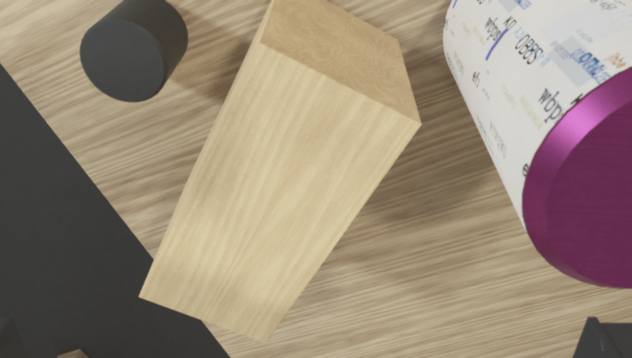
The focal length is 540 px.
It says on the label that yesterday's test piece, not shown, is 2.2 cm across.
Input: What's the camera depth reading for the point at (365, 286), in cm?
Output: It's 30.6 centimetres away.
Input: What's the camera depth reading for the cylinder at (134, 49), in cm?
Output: Somewhere near 19.6 centimetres.
